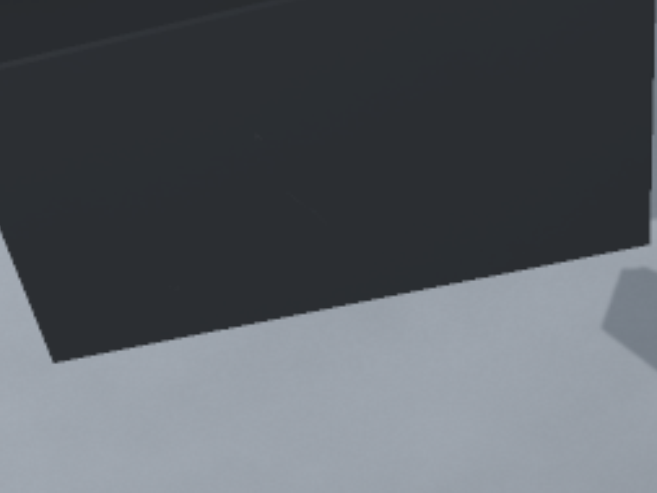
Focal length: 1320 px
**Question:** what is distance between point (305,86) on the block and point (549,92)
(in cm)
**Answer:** 2.6

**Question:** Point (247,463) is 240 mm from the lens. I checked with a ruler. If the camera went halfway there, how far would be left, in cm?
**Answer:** 12

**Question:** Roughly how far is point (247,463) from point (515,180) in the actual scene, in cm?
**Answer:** 10.1

